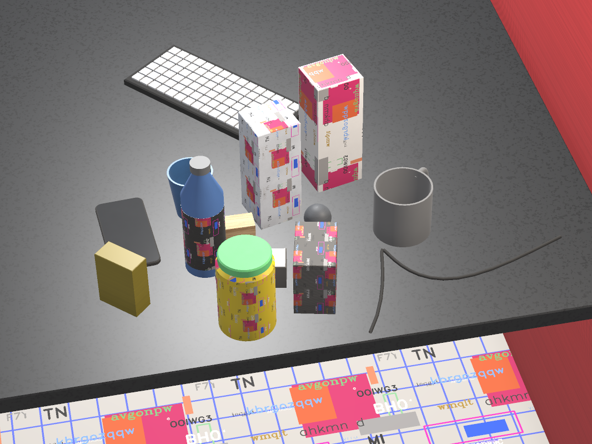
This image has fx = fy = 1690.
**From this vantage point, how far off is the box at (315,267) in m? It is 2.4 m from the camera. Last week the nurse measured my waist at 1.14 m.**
2.4 m

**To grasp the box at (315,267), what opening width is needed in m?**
0.06 m

